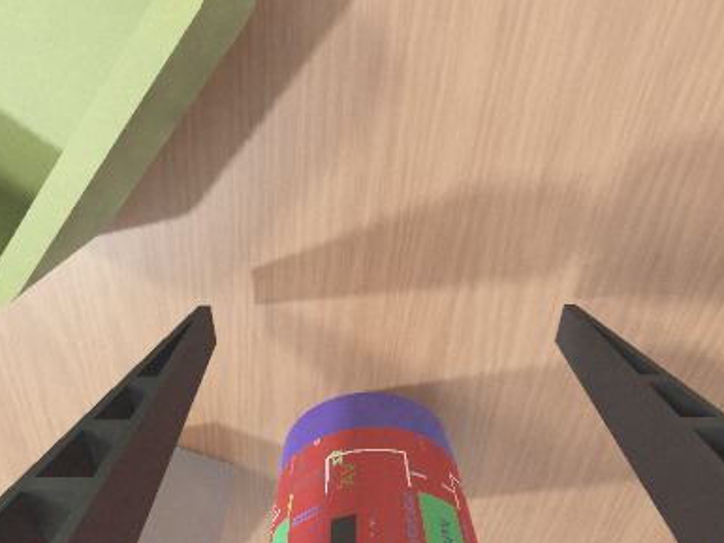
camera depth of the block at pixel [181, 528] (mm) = 139
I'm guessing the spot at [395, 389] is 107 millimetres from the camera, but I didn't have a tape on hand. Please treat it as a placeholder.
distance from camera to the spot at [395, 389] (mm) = 152
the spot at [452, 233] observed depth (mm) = 124
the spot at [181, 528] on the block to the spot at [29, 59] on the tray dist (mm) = 140
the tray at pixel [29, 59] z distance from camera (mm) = 94
